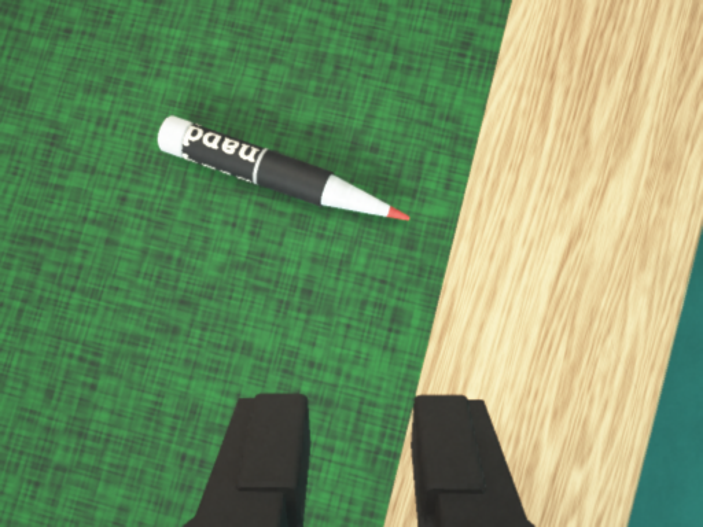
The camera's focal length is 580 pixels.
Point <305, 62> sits 0.298m from the camera.
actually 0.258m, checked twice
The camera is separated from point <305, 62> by 0.258m.
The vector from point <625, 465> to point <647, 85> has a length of 0.161m.
